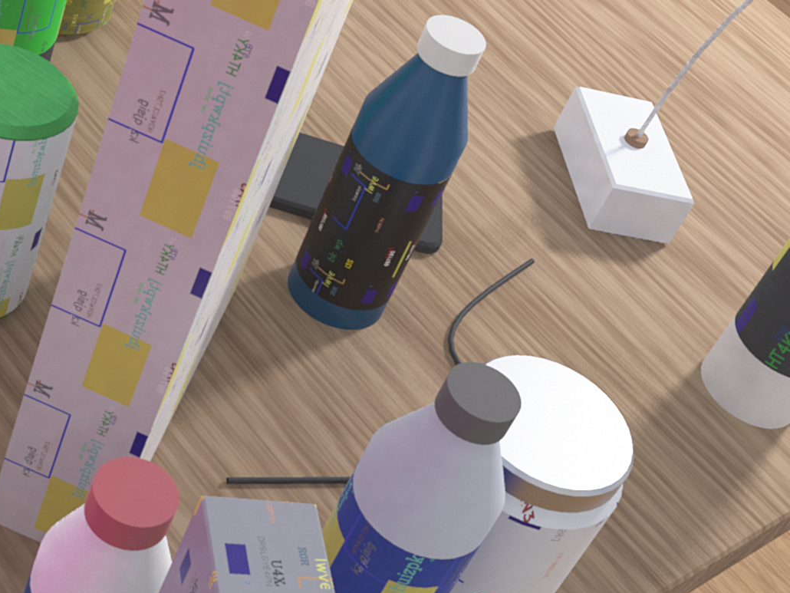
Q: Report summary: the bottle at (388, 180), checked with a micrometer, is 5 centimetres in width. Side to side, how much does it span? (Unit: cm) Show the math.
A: Actual size ~ 5.0 cm (given)
There's nothing to calculate: the width is 5.0 cm.
